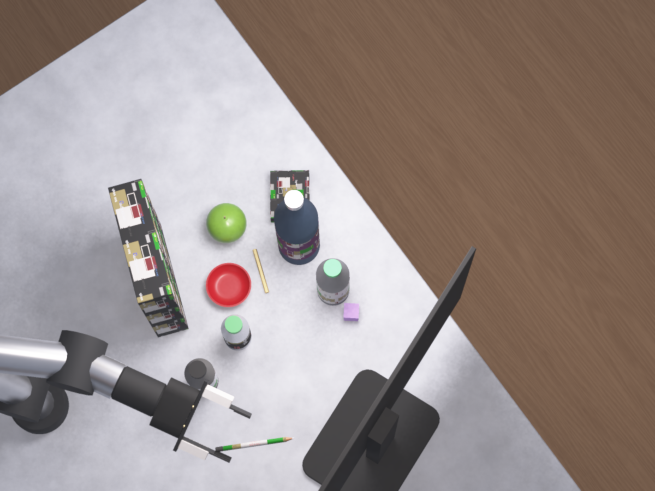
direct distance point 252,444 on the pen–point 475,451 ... 0.5 m.
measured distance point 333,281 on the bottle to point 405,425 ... 0.3 m.
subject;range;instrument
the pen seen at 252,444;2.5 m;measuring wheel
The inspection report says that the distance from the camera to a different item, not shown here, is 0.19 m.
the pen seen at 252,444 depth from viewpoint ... 2.5 m.
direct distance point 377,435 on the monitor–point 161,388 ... 0.4 m.
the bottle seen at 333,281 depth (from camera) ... 2.7 m.
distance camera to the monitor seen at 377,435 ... 2.5 m.
